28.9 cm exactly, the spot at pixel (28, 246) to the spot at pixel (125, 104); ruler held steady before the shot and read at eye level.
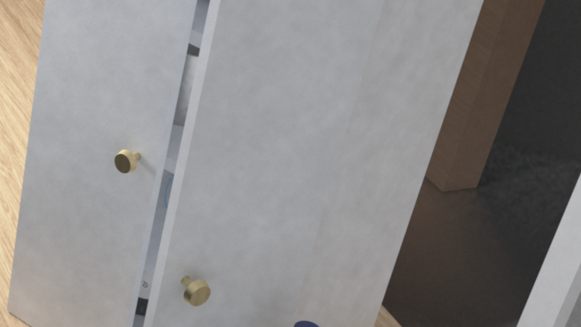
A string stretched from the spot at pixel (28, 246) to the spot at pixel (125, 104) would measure 28.9 cm.
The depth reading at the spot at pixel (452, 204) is 346.1 cm.
